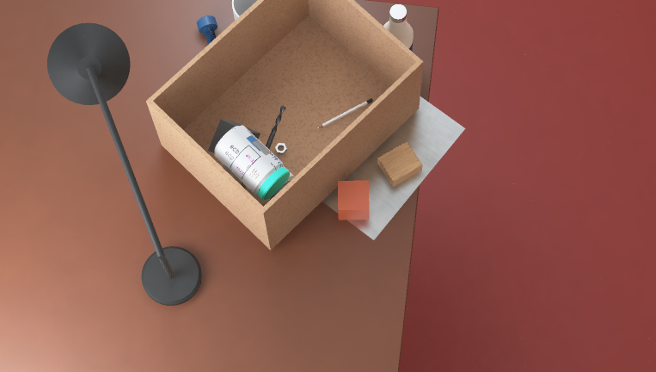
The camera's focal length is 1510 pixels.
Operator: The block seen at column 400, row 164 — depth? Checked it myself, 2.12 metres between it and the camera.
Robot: 2.12 metres
